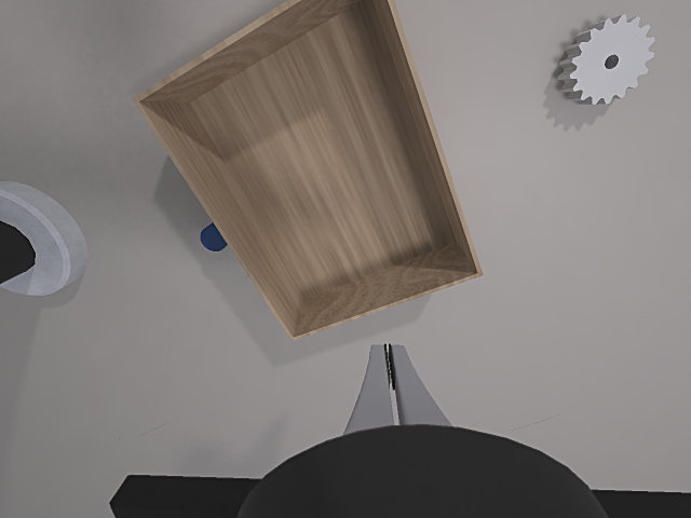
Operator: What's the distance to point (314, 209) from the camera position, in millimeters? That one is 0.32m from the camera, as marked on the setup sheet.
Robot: 320mm
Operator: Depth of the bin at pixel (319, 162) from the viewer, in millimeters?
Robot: 300mm
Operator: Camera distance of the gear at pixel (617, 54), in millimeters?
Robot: 239mm
